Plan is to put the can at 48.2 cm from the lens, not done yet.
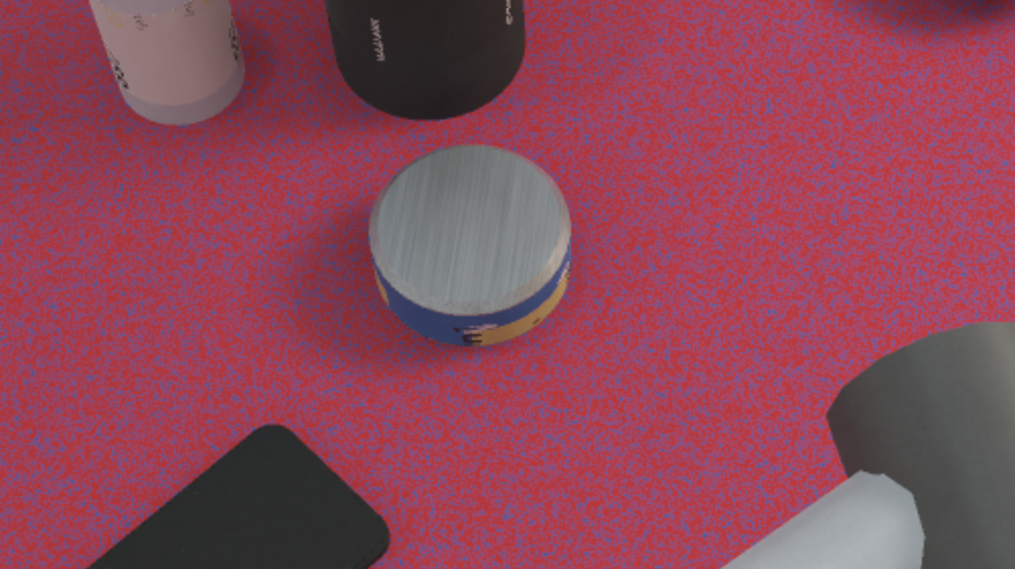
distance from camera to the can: 89 cm
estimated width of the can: 8.3 cm
